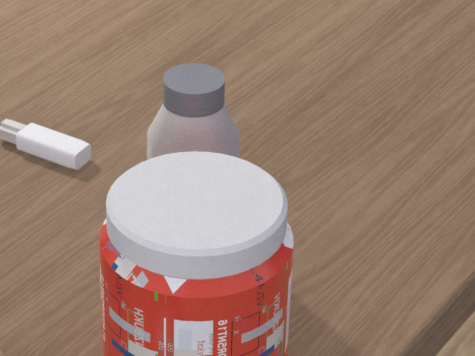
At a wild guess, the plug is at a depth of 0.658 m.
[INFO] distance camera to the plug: 0.822 m
